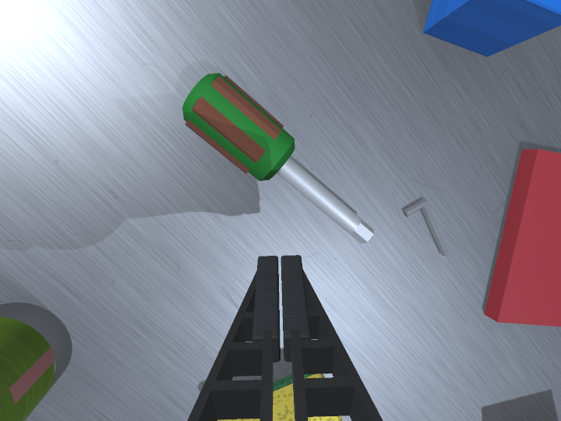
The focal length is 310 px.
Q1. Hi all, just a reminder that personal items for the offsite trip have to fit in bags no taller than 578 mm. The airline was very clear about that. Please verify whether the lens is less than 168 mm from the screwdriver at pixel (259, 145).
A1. yes

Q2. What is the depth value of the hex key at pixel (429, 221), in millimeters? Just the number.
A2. 175

